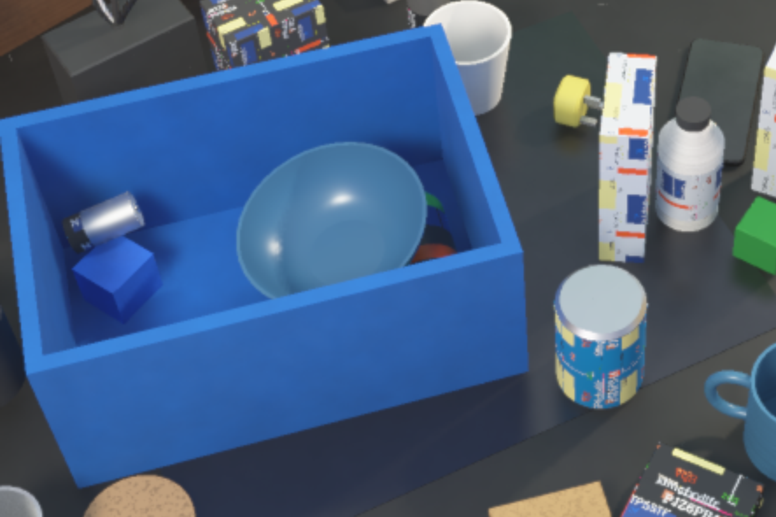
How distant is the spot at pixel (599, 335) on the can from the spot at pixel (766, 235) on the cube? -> About 0.7ft.
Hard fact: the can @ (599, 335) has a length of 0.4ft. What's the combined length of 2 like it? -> 0.8ft.
